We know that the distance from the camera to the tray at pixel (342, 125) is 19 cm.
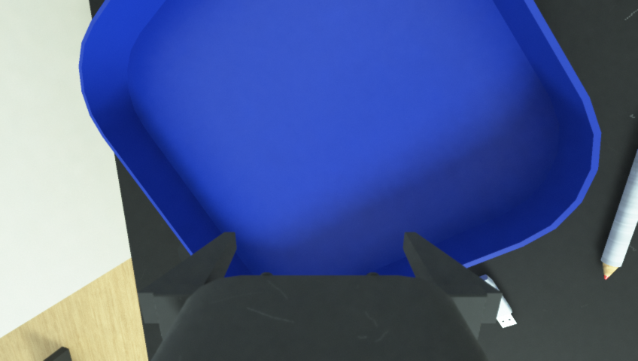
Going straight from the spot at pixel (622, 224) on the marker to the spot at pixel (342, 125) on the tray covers 15.6 cm.
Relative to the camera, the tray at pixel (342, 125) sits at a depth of 19 cm.
